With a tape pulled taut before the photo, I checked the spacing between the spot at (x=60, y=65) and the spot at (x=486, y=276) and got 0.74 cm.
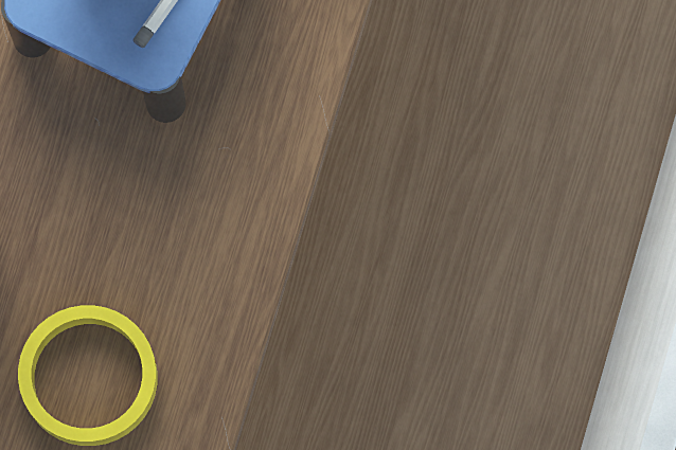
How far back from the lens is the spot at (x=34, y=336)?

around 2.29 m

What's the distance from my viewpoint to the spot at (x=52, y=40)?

around 2.26 m

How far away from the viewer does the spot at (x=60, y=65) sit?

around 2.35 m

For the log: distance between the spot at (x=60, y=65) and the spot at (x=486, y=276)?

I think there's been a mix-up: it looks like 0.74 m, not 0.74 cm.

